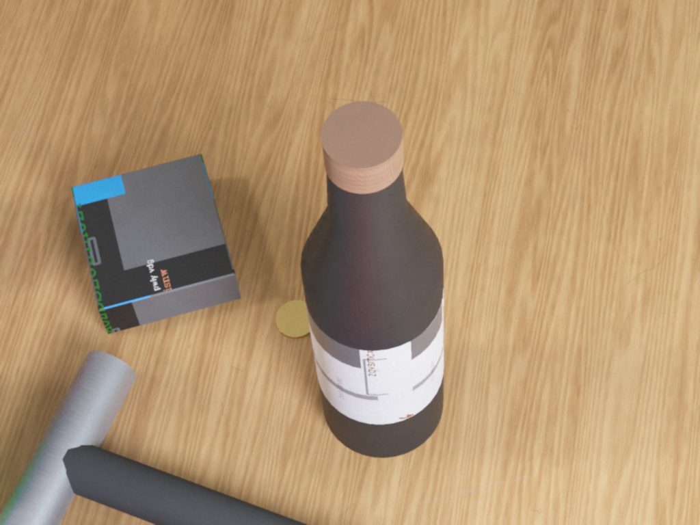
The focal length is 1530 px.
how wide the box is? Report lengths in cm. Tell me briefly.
The width across the box works out to 7 centimetres.
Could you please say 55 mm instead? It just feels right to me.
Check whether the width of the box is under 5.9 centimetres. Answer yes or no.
no
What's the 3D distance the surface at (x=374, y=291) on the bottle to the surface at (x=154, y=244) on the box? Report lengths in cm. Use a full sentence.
A string stretched from the surface at (x=374, y=291) on the bottle to the surface at (x=154, y=244) on the box would measure 20.2 centimetres.
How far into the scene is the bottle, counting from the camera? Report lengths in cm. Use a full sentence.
Relative to the camera, the bottle sits at a depth of 61.4 centimetres.
